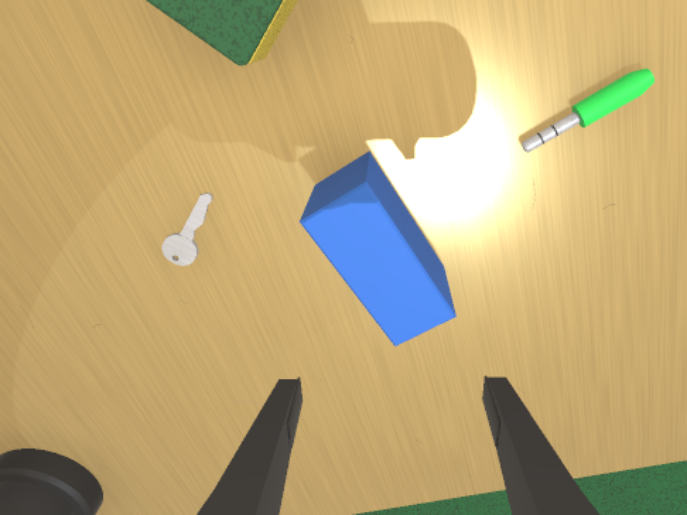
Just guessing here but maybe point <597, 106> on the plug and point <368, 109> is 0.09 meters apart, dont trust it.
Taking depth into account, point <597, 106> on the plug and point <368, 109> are 0.113 meters apart.
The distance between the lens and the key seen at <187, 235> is 0.272 meters.
